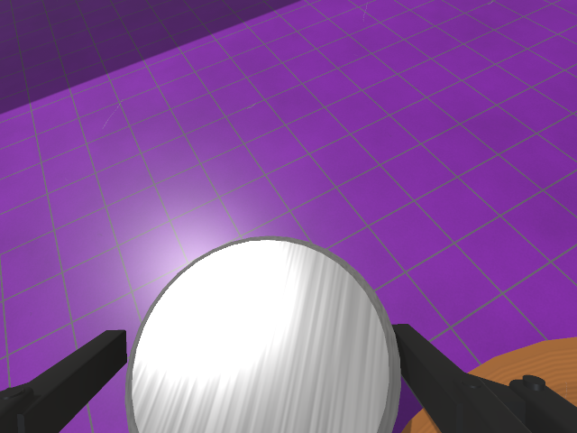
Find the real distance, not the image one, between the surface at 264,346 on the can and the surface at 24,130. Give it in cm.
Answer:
Roughly 22cm
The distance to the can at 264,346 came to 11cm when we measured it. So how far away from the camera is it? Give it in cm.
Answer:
11cm
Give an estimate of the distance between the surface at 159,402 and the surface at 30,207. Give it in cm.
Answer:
Roughly 16cm
